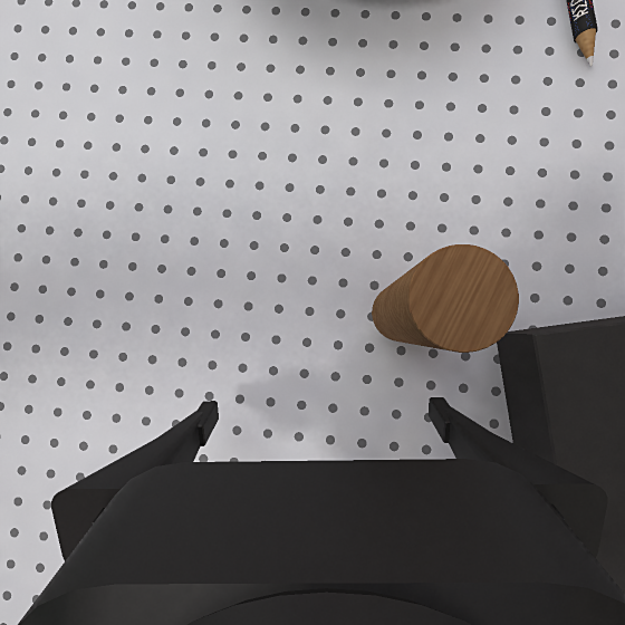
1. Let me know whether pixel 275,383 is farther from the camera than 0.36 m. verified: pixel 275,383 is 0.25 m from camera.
no
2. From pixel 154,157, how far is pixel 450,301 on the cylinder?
around 0.234 m
